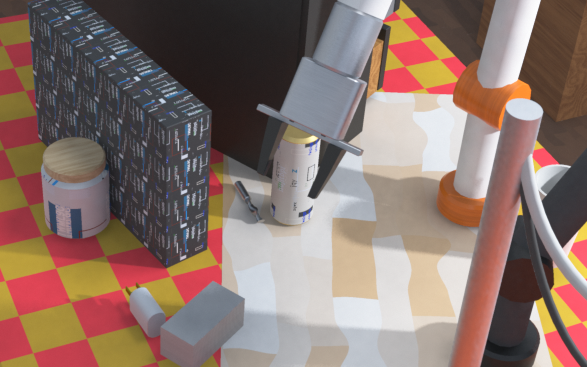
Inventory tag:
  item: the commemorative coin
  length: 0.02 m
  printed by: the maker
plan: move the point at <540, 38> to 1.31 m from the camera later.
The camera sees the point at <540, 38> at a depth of 3.1 m.
